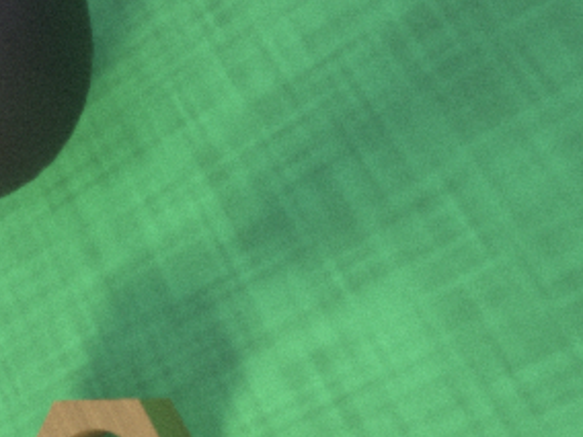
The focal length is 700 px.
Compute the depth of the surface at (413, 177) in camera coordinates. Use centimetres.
14.5 centimetres
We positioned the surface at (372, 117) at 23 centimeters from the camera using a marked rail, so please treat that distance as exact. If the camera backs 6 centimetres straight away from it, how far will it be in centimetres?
29 centimetres
